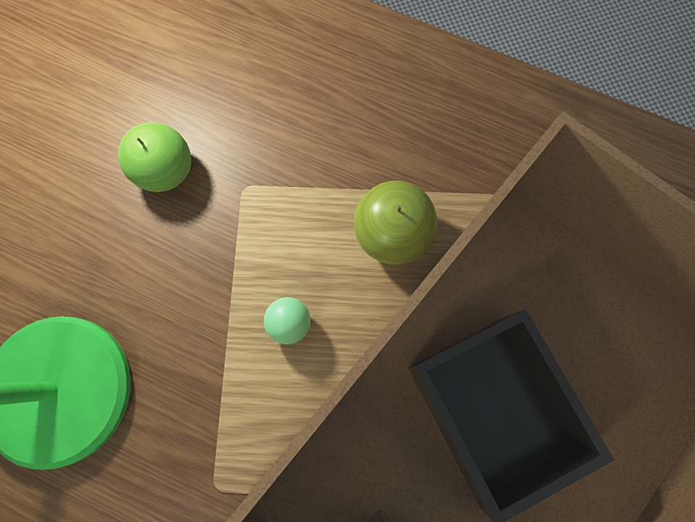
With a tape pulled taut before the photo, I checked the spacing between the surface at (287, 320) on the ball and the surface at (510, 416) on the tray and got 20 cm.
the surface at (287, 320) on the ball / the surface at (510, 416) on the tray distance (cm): 20
